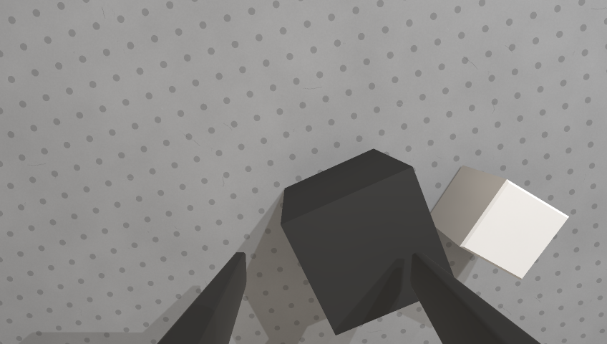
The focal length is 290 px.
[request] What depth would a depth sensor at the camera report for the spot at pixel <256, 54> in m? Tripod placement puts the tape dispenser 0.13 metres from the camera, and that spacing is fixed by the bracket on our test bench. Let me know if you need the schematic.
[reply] 0.159 metres
